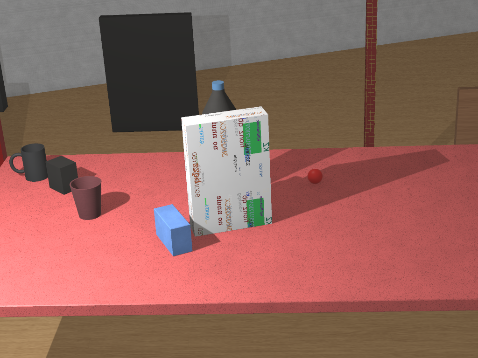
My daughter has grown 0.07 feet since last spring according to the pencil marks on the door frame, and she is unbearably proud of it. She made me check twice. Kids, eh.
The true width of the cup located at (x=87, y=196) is 0.2 feet.
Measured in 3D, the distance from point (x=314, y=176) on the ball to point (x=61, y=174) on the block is 2.2 feet.
